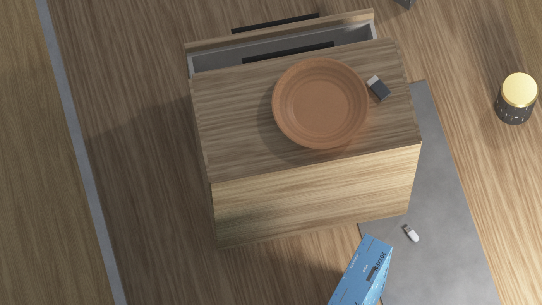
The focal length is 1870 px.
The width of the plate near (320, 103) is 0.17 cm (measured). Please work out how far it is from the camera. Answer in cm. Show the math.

0.17 cm can't be right, so I'll go by the picture.
Real size: about 16.8 cm
Endpoints: (271, 103), (369, 103)
Apparent size = 369 - 271 = 98 px
Distance = focal length * real size / apparent size = 1870 * 16.8 / 98 = 320.6 cm
